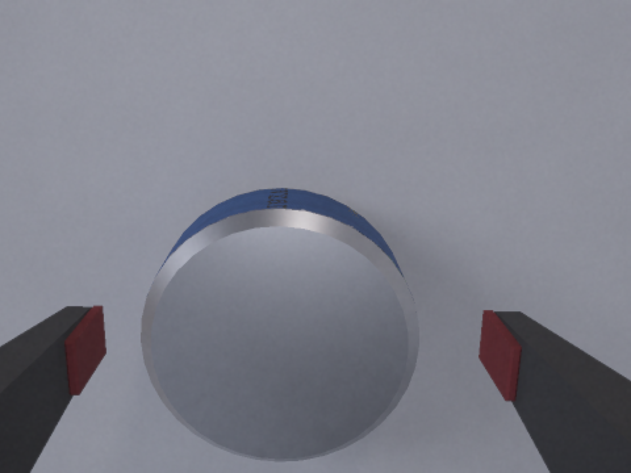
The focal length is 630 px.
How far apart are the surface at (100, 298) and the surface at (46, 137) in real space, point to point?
About 5.8 centimeters.

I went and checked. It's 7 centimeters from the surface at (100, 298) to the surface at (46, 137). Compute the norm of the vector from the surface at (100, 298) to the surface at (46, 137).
7 centimeters.

